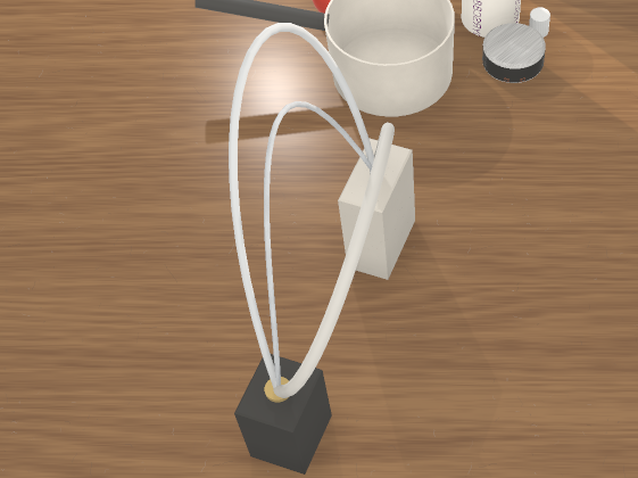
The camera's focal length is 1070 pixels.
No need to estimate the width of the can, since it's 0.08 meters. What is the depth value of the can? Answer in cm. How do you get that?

Real span = 8.0 cm (from the question)
Endpoints: (482, 52), (544, 52)
Span in the image = 544 - 482 = 62 px
Depth = focal length * real span / span in the image = 1070 * 8.0 / 62 = 138.1 cm
